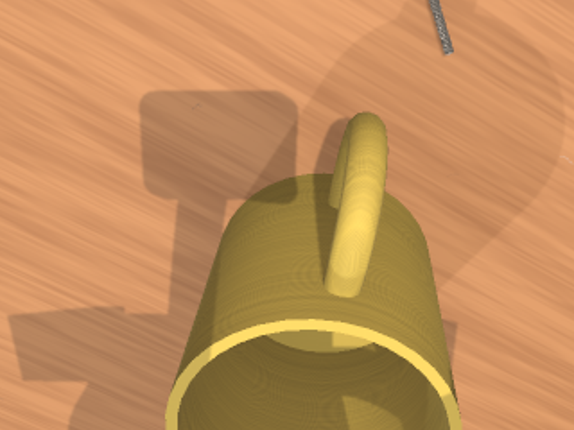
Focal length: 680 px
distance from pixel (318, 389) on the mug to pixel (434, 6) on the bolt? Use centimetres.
Looks like 13.3 cm.
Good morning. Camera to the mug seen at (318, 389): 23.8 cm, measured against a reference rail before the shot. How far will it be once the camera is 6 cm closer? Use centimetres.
That would be 17.8 cm.
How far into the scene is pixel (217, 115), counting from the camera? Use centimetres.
It's 21.7 cm away.
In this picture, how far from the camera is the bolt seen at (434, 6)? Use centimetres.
Depth: 19.1 cm.
